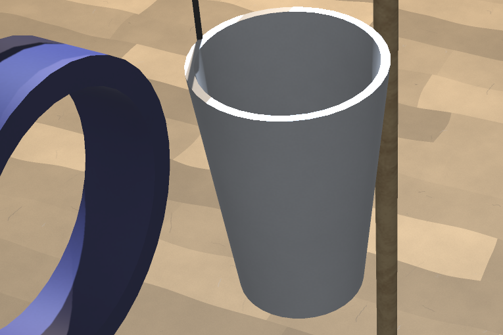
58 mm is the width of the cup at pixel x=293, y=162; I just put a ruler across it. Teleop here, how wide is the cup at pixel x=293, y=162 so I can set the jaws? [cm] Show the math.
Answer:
Physical size ≈ 5.8 cm, as given
So the width is 5.8 cm.
